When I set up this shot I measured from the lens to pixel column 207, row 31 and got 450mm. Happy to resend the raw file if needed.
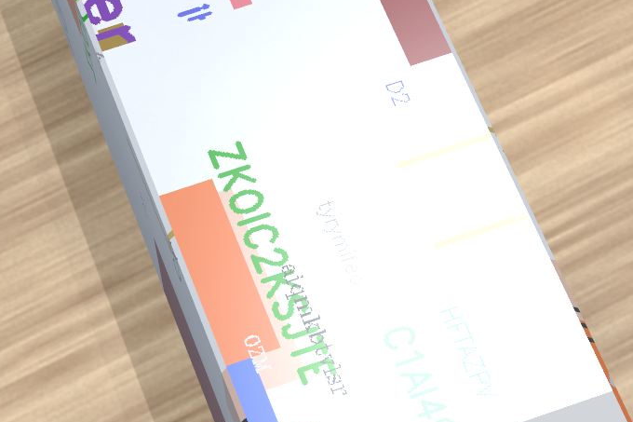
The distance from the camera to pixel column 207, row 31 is 450mm.
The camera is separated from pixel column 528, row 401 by 413mm.
